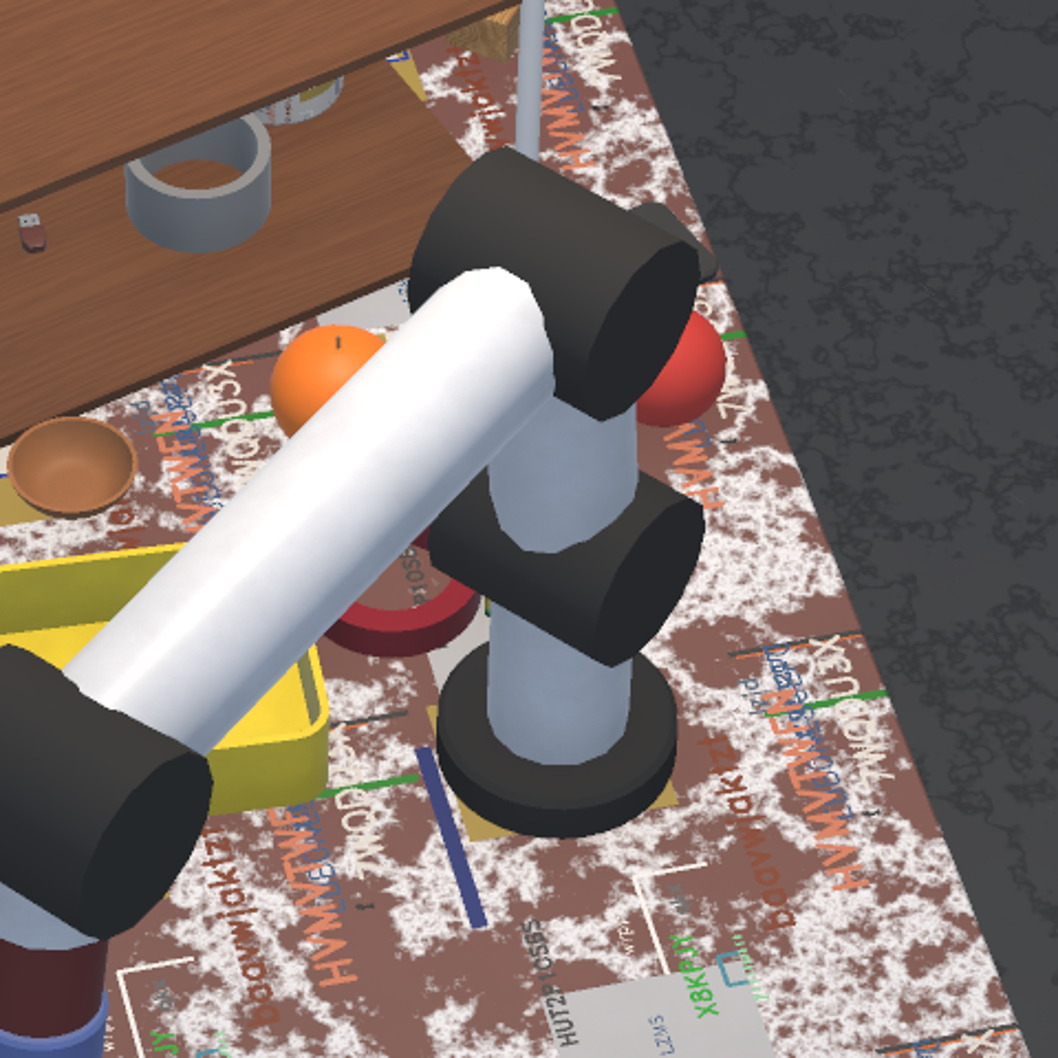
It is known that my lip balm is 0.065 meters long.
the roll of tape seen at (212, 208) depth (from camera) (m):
3.7
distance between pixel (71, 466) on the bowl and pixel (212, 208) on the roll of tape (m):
0.2
